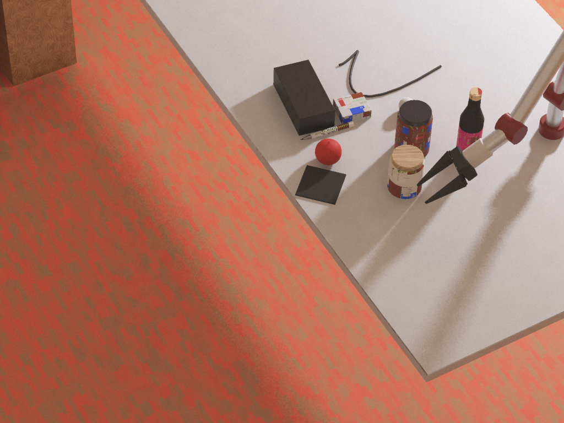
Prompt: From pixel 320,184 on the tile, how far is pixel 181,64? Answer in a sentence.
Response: The straight-line distance between pixel 320,184 on the tile and pixel 181,64 is 161cm.

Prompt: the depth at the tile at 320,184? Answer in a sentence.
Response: The distance from the camera to the tile at 320,184 is 446cm.

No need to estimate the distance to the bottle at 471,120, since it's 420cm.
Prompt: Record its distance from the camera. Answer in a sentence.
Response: The distance from the camera to the bottle at 471,120 is 420cm.

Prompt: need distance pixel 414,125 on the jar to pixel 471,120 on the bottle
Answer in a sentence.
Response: Going straight from pixel 414,125 on the jar to pixel 471,120 on the bottle covers 13cm.

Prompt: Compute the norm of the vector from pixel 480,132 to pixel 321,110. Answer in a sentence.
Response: Between pixel 480,132 and pixel 321,110, the distance is 39cm.

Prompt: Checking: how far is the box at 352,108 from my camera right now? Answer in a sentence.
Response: Seen from the camera, the box at 352,108 lies at a depth of 439cm.

